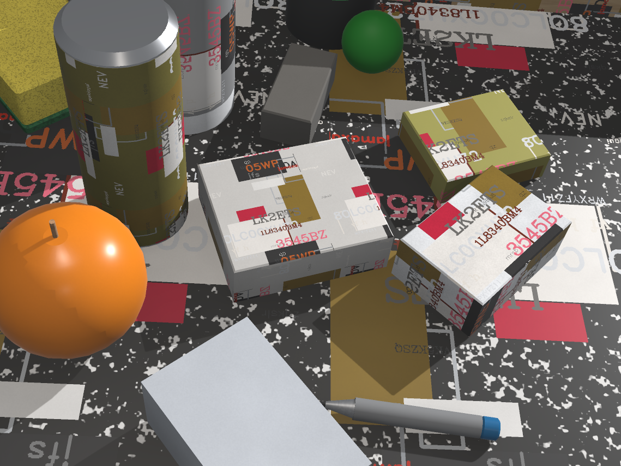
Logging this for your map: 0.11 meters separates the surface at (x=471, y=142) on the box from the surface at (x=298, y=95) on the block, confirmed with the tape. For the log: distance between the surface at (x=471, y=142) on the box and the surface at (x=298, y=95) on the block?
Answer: 0.11 meters
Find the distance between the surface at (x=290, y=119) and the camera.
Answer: The depth is 0.519 meters.
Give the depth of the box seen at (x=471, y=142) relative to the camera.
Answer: Depth: 0.521 meters.
